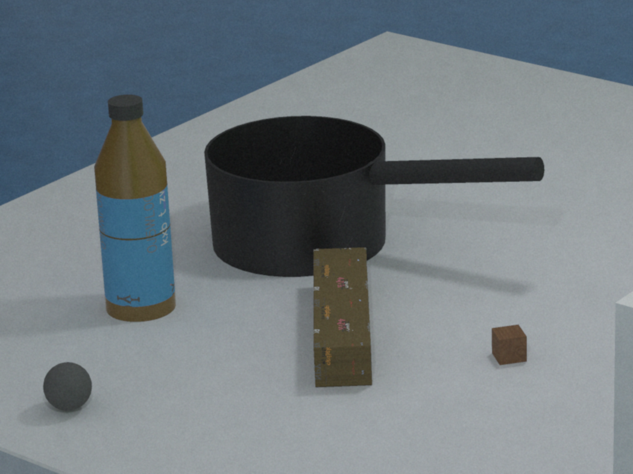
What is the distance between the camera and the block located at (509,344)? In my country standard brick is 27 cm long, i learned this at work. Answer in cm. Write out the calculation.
True size ≈ 3.0 cm
Edge pixels: (492, 347), (526, 342)
Size in pixels = √((526 - 492)² + (347 - 342)²) = 34 px
Focal length ≈ 2340 px
Distance = focal length · true size / size in pixels = 2340 · 3.0 / 34 = 206.5 cm
